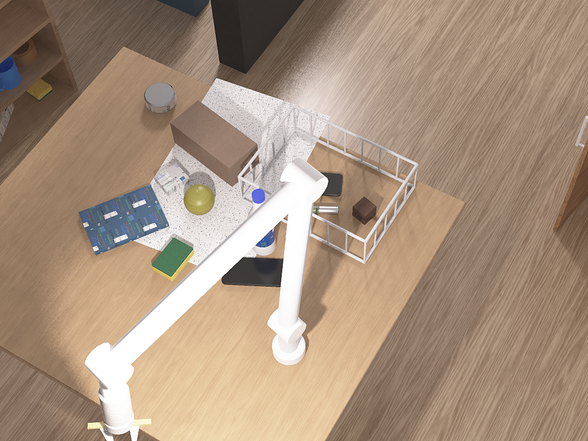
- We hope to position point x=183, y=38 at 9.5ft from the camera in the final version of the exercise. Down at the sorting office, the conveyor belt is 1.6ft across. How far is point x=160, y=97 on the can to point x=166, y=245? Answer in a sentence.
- Going straight from point x=160, y=97 on the can to point x=166, y=245 covers 1.5ft.
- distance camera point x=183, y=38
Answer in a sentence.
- Along the camera's viewing axis, point x=183, y=38 is 12.3ft out.
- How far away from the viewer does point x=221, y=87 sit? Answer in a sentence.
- Point x=221, y=87 sits 8.8ft from the camera.
